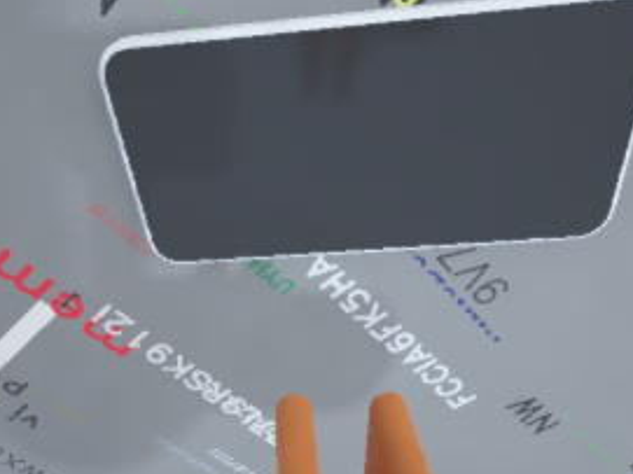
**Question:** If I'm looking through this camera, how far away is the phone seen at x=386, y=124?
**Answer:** roughly 16.7 centimetres

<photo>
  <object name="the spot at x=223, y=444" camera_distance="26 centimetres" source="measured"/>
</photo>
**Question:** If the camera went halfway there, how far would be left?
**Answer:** 13 centimetres

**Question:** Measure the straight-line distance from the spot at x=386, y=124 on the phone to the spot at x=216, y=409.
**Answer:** roughly 15.4 centimetres

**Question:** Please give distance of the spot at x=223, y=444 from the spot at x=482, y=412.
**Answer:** roughly 12.6 centimetres

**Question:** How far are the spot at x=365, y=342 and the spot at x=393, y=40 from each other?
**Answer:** roughly 11.8 centimetres

